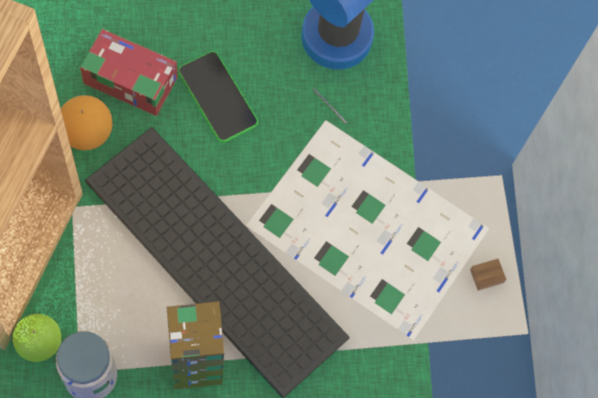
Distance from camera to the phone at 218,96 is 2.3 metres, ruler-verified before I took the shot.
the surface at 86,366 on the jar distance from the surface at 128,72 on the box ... 0.54 metres
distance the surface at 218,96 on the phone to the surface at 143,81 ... 0.14 metres
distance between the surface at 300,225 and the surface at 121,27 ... 0.49 metres
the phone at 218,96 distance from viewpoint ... 2.3 metres
